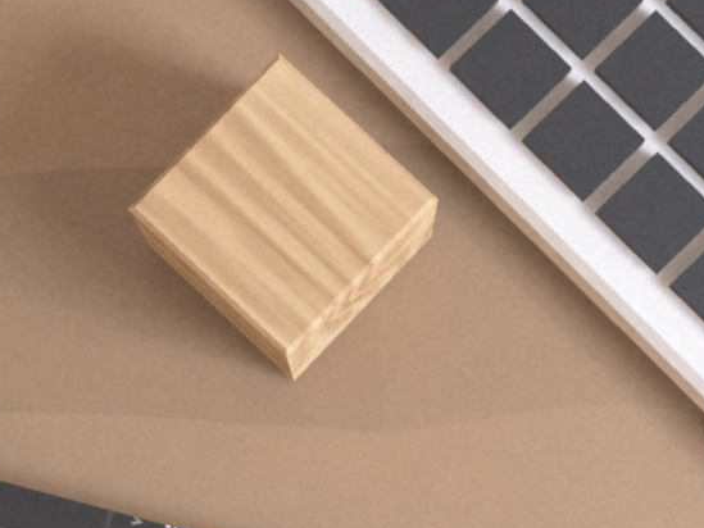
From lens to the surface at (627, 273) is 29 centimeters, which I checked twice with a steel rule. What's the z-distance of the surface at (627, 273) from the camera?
29 centimeters

